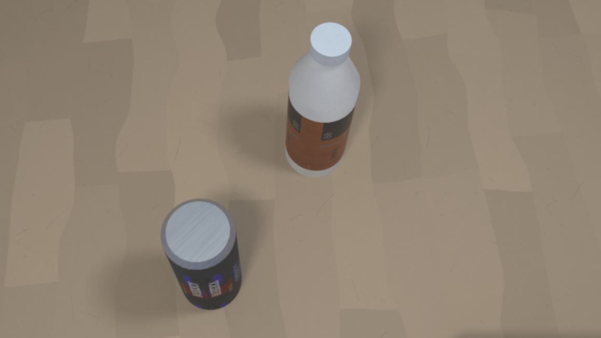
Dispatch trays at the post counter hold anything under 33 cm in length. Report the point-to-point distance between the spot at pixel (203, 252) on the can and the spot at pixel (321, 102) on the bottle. approx. 14.8 cm
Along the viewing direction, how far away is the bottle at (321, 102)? approx. 51.2 cm
